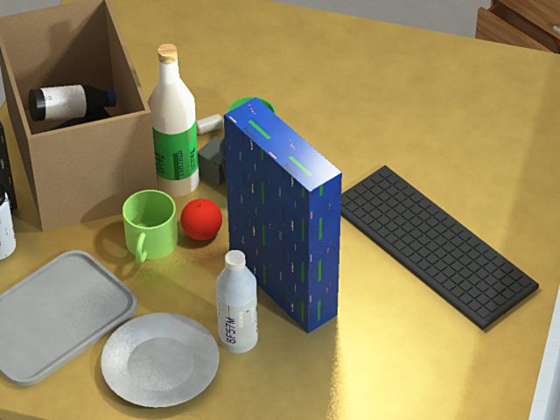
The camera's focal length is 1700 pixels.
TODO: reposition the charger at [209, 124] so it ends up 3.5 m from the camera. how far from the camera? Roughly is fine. around 3 m
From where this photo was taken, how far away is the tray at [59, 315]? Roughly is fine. around 2.7 m
